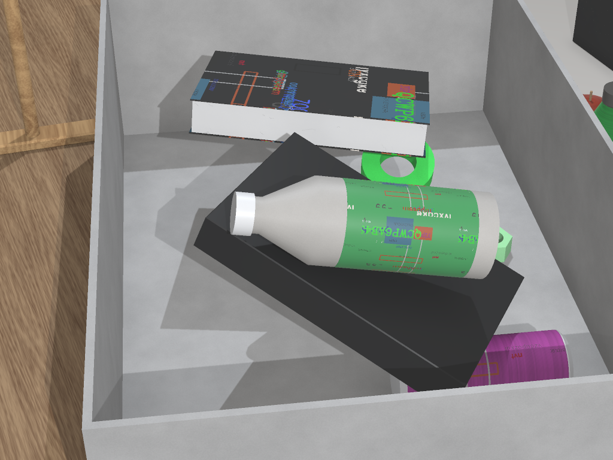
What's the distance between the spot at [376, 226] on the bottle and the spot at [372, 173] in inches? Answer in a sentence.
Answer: In the real scene, the spot at [376, 226] on the bottle and the spot at [372, 173] are separated by 8.7 inches, point to point.
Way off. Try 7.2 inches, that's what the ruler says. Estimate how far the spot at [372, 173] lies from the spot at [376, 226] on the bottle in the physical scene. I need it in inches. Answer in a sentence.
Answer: The distance from the spot at [376, 226] on the bottle to the spot at [372, 173] is 7.2 inches.
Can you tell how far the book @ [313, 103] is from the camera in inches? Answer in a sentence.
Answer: The camera is separated from the book @ [313, 103] by 32.3 inches.
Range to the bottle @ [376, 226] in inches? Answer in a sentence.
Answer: The depth at the bottle @ [376, 226] is 26.1 inches.
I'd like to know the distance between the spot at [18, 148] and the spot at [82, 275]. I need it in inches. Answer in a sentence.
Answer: Going straight from the spot at [18, 148] to the spot at [82, 275] covers 7.4 inches.
